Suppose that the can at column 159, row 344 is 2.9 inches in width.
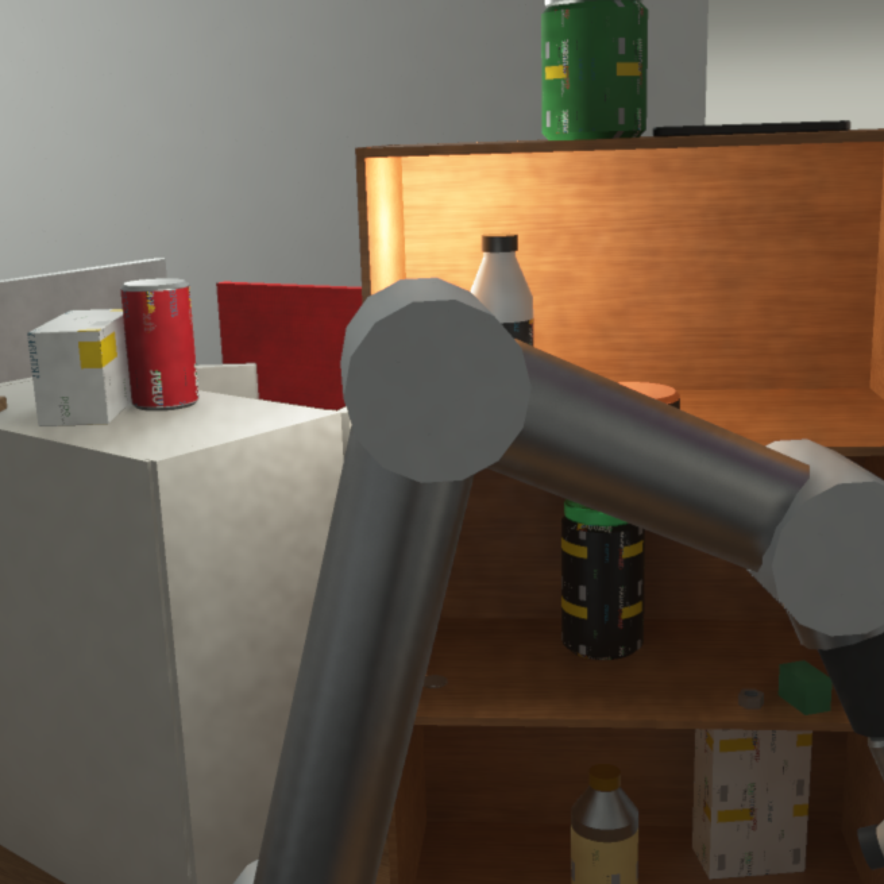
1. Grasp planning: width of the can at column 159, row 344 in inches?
2.9 inches
